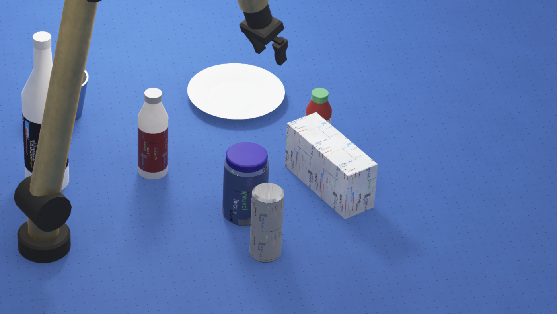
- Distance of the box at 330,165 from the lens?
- 11 ft
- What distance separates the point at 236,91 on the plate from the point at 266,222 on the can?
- 1.7 ft
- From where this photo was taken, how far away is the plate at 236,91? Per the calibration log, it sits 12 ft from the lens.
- 12 ft
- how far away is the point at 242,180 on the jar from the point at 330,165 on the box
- 0.6 ft
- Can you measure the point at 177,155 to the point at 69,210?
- 1.1 ft
